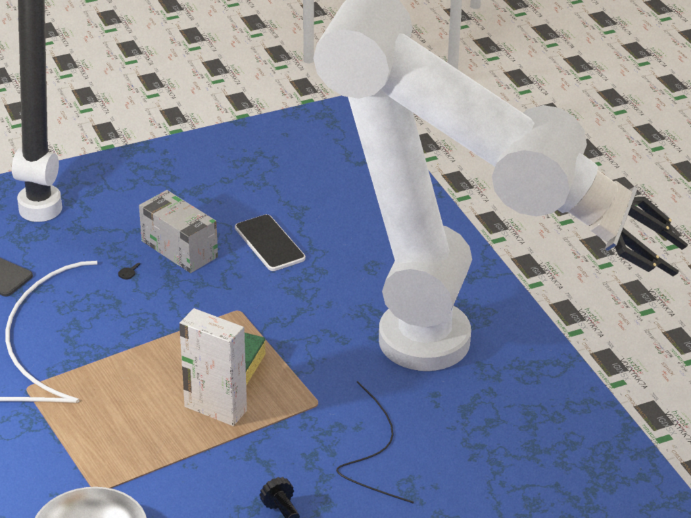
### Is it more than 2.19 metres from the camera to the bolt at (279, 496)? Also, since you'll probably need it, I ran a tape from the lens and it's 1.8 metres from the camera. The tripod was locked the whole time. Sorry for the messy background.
No

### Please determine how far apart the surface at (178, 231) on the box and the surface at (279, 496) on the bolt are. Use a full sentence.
Going straight from the surface at (178, 231) on the box to the surface at (279, 496) on the bolt covers 0.43 metres.

